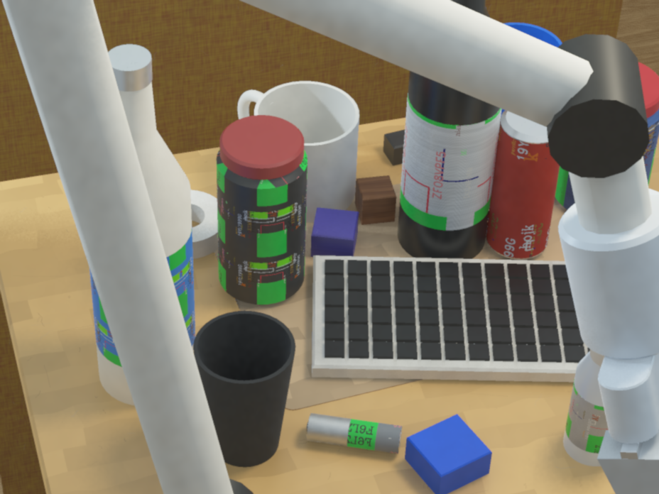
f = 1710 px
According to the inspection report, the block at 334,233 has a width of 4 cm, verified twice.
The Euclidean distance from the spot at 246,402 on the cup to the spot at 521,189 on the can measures 34 cm.
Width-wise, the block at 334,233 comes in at 4 cm.
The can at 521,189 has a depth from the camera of 147 cm.
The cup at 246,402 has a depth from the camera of 128 cm.
